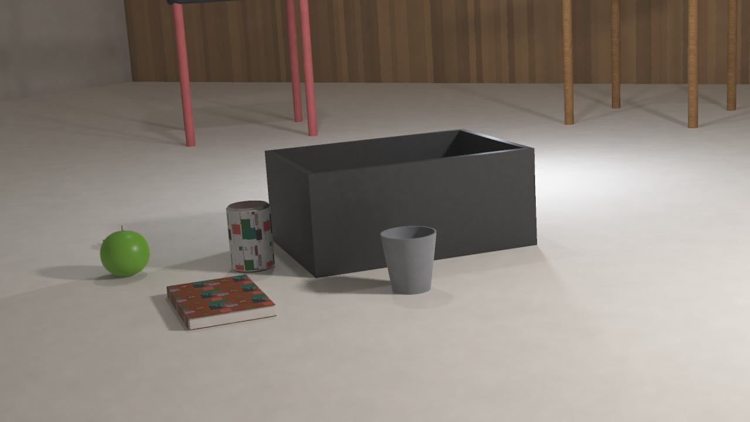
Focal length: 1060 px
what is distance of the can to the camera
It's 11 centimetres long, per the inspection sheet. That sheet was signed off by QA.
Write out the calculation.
Real span ≈ 11.0 cm (from the question)
Opposite edges: (247, 200), (253, 271)
Span in the image = √((253 - 247)² + (271 - 200)²) = 71 px
Depth = focal length · real span / span in the image = 1060 · 11.0 / 71 = 164.2 cm
